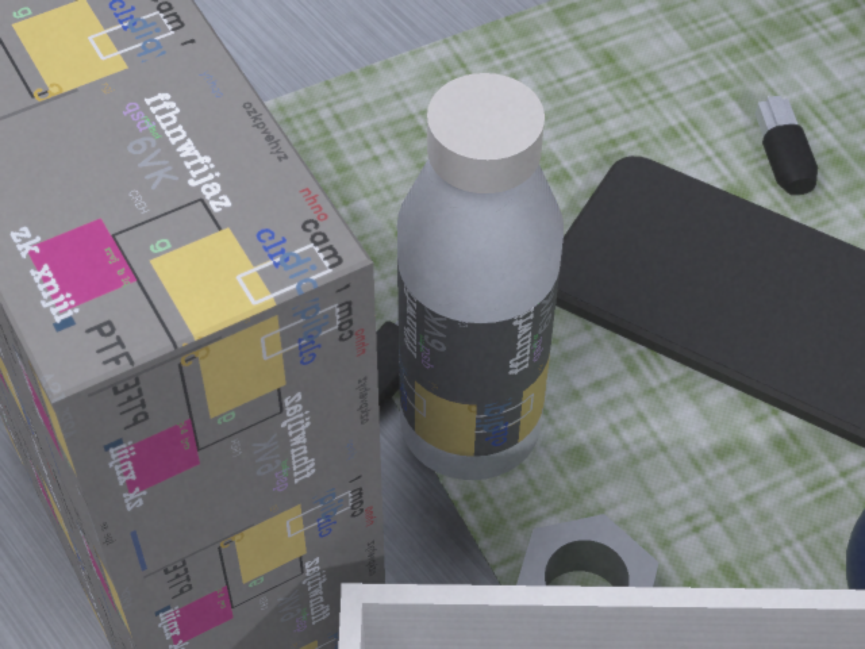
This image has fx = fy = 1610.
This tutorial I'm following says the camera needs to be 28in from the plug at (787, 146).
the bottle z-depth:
17in.
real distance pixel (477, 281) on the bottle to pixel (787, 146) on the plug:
8in.
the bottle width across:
2in.
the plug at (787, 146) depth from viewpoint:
23in.
